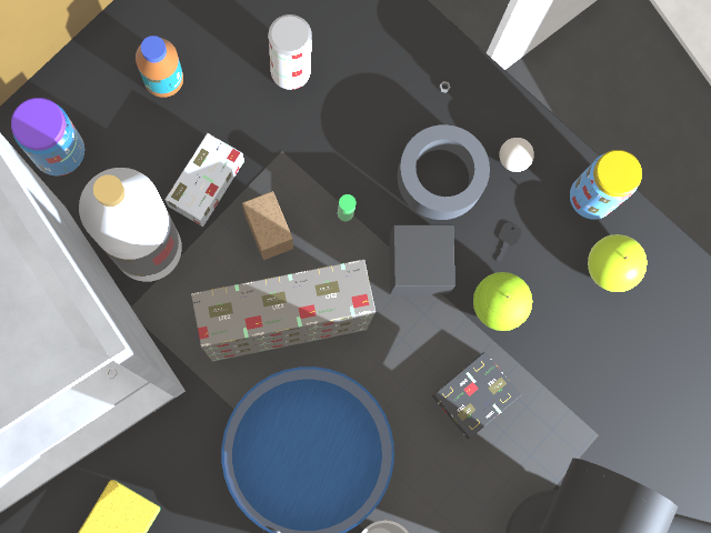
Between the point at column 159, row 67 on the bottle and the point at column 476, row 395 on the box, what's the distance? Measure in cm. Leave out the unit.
56.9

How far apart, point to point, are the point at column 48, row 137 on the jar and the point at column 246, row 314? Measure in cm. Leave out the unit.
32.9

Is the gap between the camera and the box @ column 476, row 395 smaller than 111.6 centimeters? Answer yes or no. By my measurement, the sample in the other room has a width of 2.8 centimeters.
No.

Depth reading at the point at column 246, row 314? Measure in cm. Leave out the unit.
127.6

